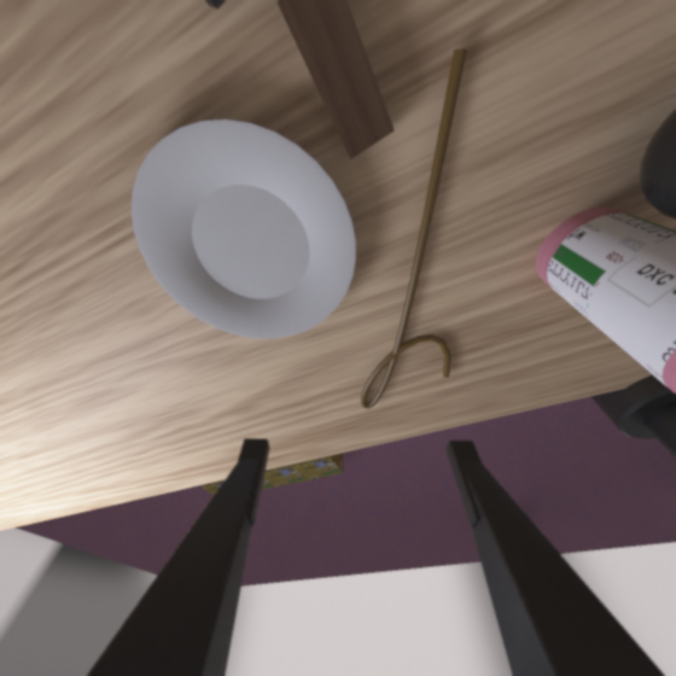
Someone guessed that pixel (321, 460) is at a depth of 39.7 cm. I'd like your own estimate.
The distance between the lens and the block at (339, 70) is 13.6 cm.
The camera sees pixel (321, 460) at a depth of 156.9 cm.
